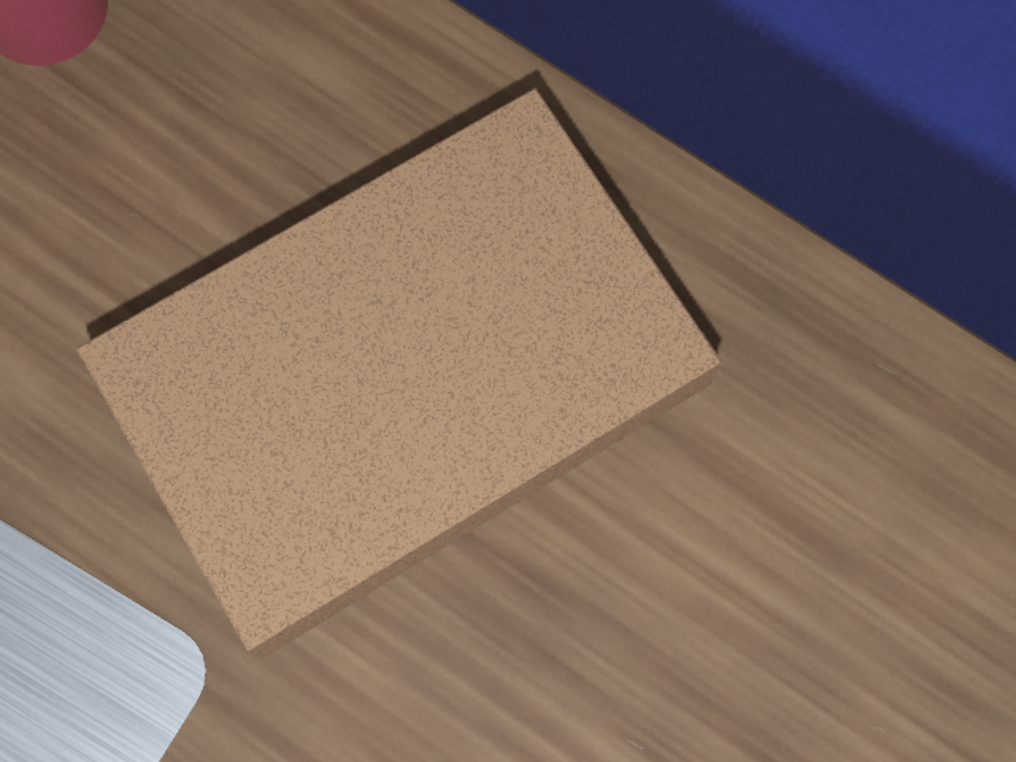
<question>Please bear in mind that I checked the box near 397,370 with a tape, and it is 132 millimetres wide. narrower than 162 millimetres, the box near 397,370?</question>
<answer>yes</answer>
